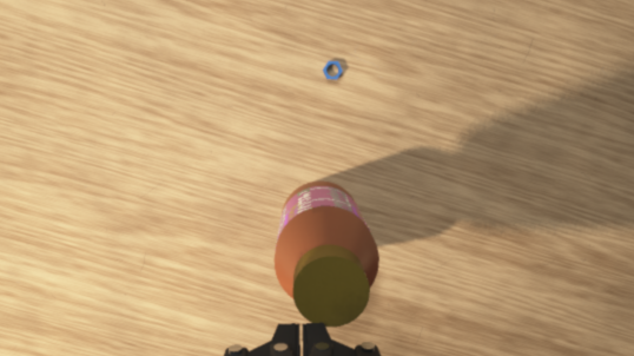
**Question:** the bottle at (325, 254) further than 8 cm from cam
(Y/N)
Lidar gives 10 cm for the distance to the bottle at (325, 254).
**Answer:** Y.

